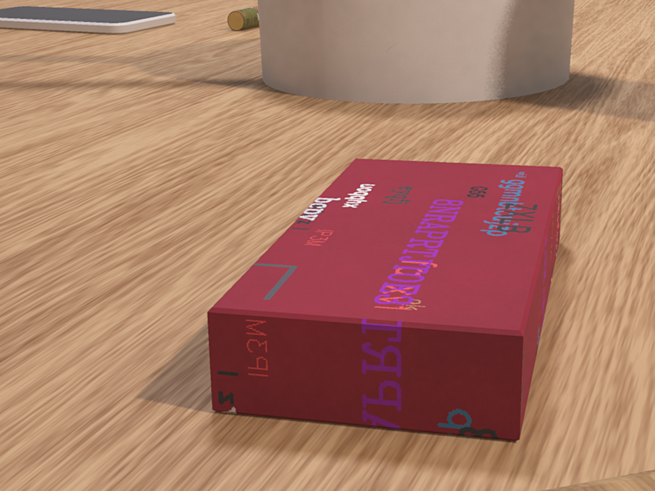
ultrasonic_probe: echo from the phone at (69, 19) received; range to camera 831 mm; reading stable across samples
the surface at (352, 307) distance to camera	226 mm
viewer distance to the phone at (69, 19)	831 mm
